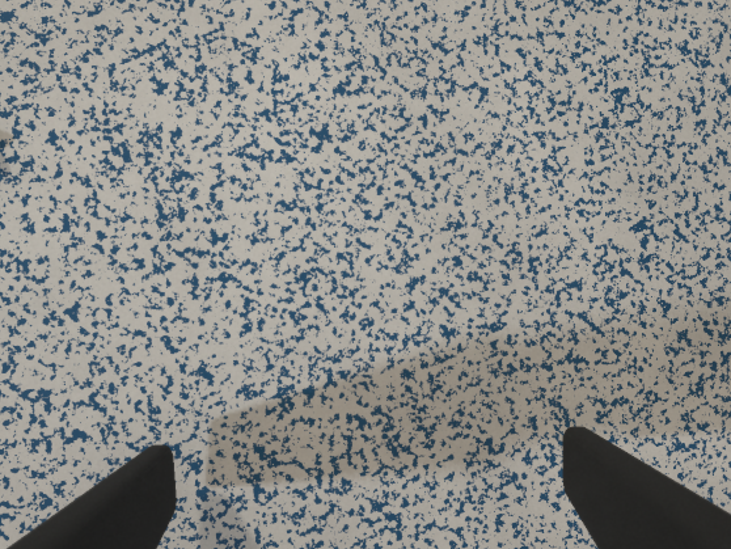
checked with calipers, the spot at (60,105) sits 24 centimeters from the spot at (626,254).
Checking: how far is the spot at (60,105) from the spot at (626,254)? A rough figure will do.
24 centimeters
